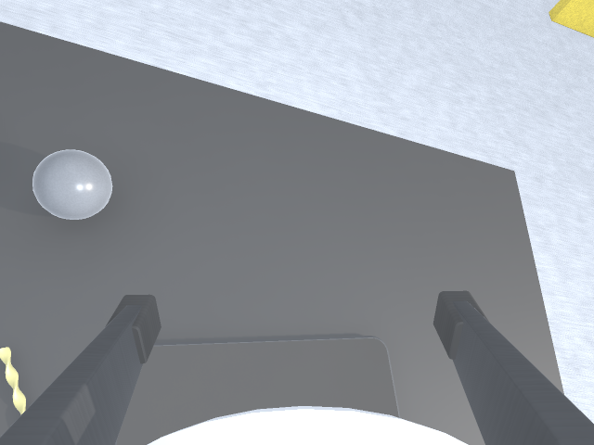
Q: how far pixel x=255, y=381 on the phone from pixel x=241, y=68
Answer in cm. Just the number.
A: 143.6
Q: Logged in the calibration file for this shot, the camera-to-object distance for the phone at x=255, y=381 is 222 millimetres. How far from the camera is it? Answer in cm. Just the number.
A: 22.2
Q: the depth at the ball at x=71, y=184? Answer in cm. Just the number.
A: 21.1
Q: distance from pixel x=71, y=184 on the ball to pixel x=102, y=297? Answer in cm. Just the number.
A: 6.4
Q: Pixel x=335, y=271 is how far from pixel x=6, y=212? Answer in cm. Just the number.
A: 20.3
